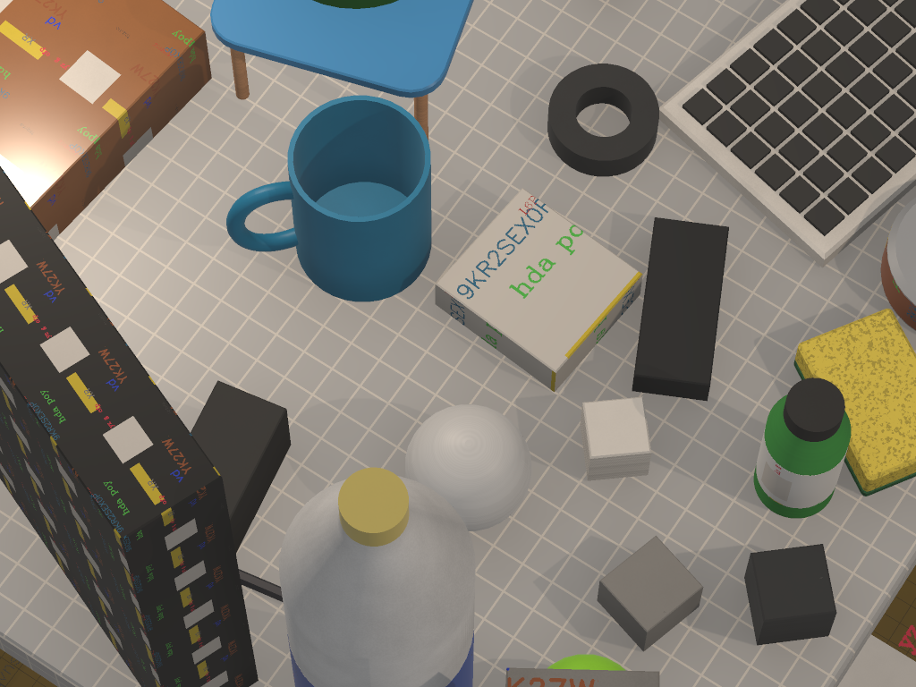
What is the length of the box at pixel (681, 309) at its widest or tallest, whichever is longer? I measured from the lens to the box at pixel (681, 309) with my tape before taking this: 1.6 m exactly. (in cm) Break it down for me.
Depth = 160.0 cm (from the question)
Edges: (670, 396), (692, 222)
Span in pixels = sqrt((692 - 670)^2 + (396 - 222)^2) = 175 px
Focal length ≈ 3030 px
Physical span = depth * span in pixels / focal length = 160.0 * 175 / 3030 = 9.2 cm
